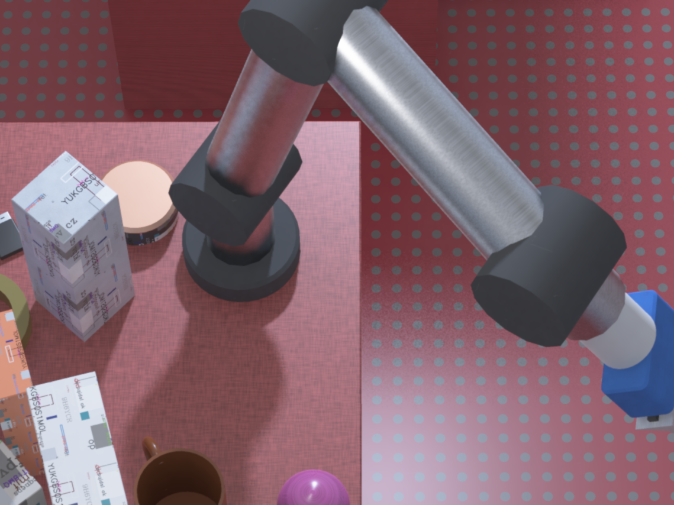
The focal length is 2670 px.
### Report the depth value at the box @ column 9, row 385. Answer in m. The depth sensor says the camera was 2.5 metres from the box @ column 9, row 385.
2.5 metres.

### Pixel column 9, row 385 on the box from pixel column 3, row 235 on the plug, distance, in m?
About 0.32 metres.

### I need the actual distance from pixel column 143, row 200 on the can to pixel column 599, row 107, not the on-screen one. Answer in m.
About 1.28 metres.

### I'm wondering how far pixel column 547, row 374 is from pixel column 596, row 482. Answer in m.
About 0.17 metres.

